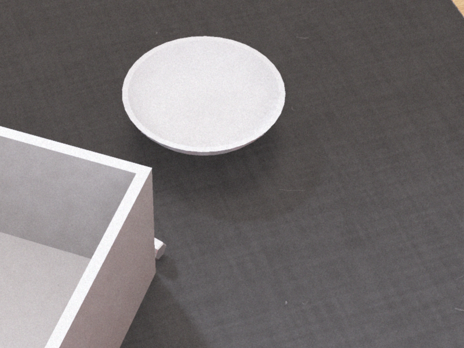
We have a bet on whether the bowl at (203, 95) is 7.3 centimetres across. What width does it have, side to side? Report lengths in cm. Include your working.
Depth ≈ 64.8 cm
Edge pixels: (122, 95), (284, 95)
Apparent size = 284 − 122 = 162 px
Focal length ≈ 1260 px
Real size = depth × apparent size ÷ focal length = 64.8 × 162 ÷ 1260 = 8.3 cm
